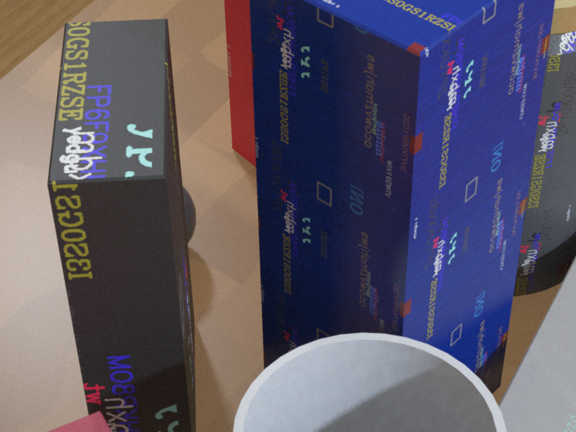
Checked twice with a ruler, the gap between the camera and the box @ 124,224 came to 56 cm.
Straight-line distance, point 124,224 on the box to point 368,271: 11 cm.
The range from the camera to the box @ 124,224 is 56 cm.
